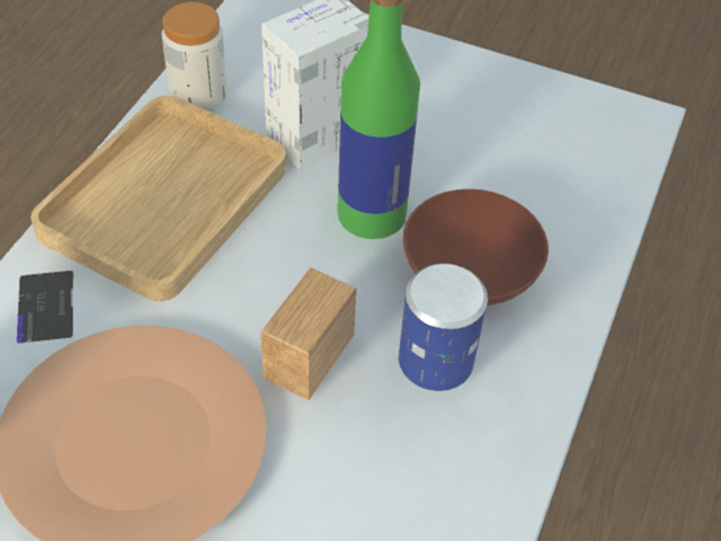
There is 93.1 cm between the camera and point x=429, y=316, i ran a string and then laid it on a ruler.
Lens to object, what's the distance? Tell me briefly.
93.1 cm.
